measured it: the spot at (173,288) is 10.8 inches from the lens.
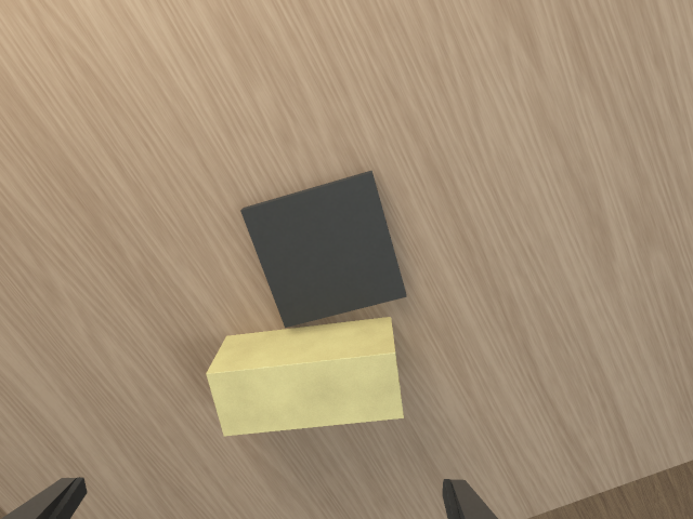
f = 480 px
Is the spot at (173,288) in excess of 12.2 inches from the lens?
No.
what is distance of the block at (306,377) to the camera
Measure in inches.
9.6
